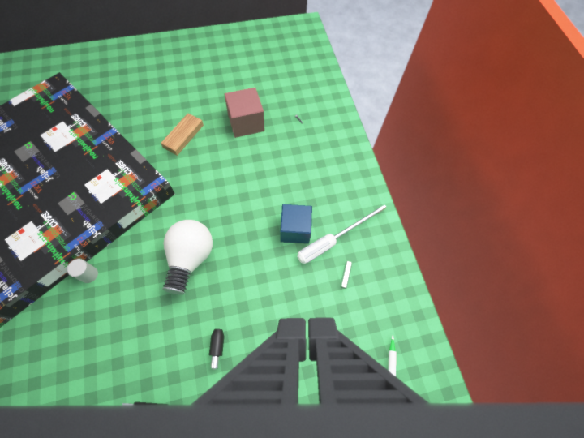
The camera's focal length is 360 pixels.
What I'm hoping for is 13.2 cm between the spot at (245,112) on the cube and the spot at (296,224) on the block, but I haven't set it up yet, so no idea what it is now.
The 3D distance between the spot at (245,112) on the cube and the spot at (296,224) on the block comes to 17.4 cm.
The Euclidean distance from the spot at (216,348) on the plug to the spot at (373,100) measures 134.5 cm.
